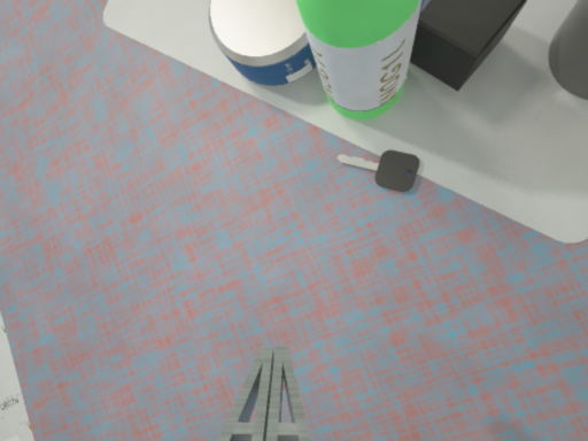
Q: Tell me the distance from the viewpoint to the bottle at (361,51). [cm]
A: Approximately 12.8 centimeters
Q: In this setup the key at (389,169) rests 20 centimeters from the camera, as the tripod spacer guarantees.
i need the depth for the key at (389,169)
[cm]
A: 20 centimeters
